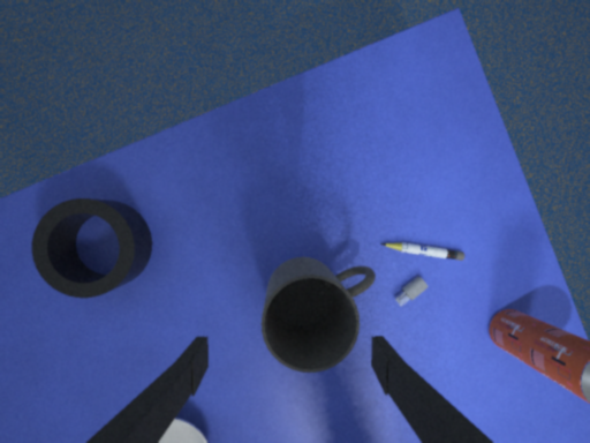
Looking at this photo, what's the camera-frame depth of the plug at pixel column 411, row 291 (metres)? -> Somewhere near 0.391 meters.
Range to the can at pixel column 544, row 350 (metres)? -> 0.323 meters.
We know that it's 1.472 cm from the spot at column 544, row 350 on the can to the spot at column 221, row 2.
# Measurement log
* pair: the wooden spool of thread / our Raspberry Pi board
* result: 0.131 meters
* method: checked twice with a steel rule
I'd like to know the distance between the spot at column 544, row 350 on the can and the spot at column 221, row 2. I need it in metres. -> I think there's been a mix-up: it looks like 1.472 meters, not 1.472 cm.
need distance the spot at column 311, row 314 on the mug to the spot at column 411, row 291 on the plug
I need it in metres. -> ~0.128 meters
